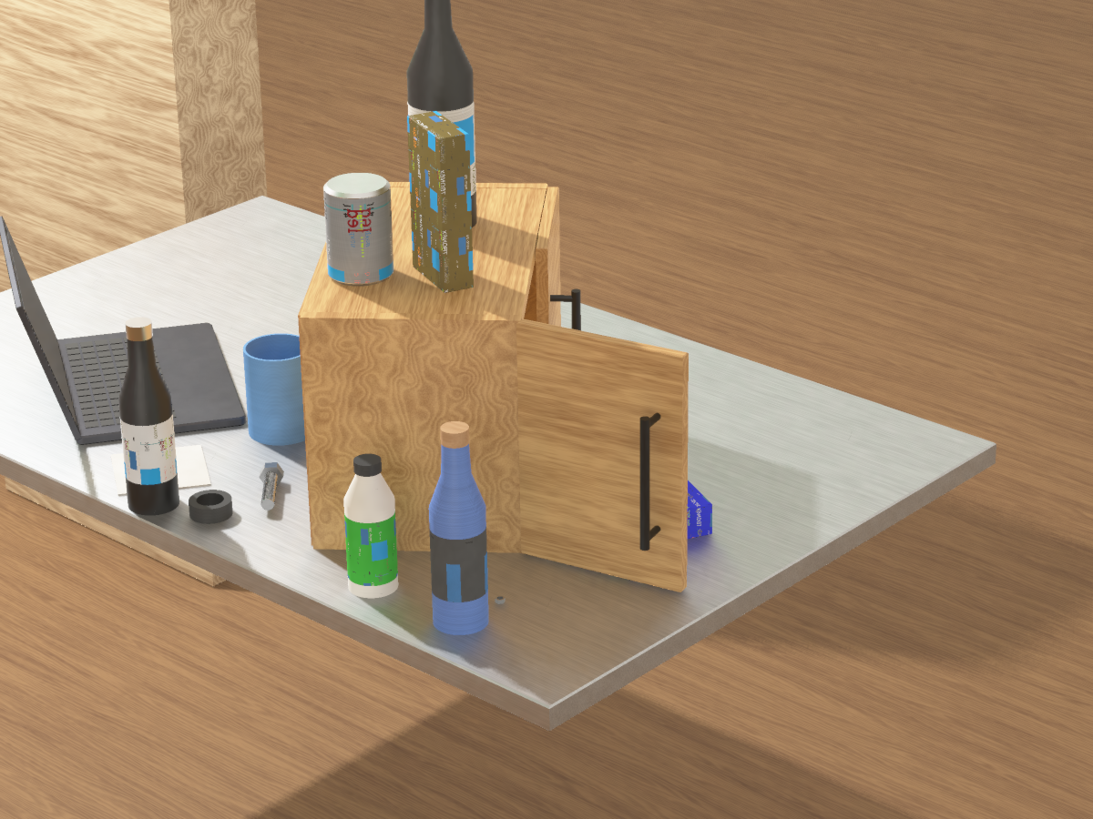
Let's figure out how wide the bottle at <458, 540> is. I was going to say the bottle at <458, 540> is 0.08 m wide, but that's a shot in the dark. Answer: About 0.06 m
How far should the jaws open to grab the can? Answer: About 0.07 m
